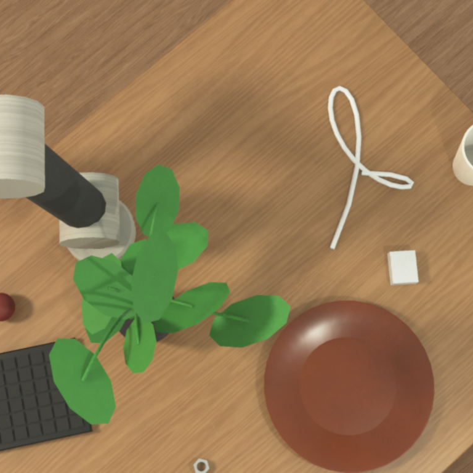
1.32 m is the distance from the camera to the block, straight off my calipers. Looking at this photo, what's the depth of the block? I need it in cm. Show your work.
Depth ~ 132.0 cm (as stated)
So the depth is 132.0 cm.
